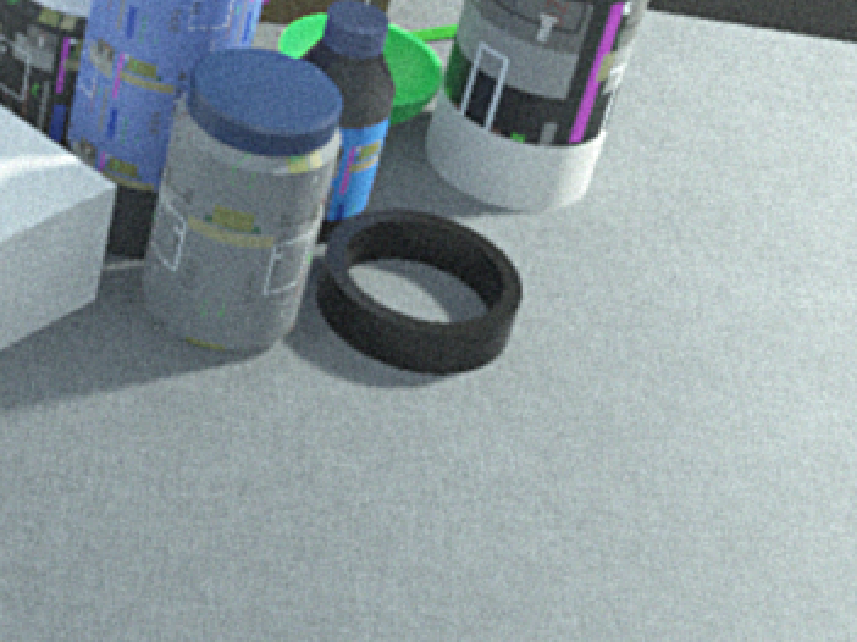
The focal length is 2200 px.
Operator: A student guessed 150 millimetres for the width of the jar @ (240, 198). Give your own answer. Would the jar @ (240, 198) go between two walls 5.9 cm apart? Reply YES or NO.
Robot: NO
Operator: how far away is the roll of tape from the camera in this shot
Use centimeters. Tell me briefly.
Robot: Roughly 98.8 cm.
